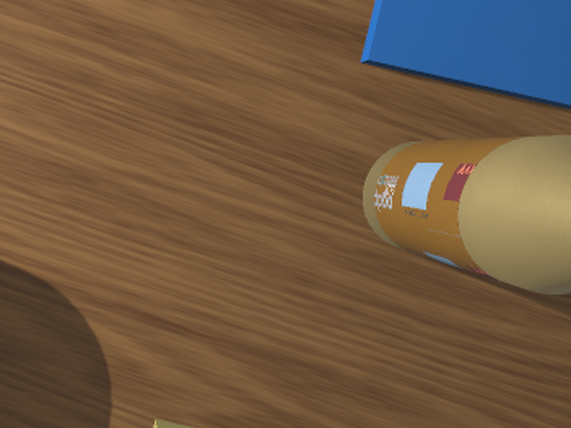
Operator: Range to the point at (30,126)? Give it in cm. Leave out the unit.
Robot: 29.7
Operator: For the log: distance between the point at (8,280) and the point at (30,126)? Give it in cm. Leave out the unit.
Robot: 6.9
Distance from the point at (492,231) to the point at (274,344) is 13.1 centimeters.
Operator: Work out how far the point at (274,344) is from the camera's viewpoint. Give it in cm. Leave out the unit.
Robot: 33.1
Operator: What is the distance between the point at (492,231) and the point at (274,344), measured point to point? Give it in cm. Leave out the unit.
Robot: 13.1
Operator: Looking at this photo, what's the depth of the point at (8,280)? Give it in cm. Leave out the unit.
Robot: 30.1
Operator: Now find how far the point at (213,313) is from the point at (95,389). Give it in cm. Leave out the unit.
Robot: 6.4
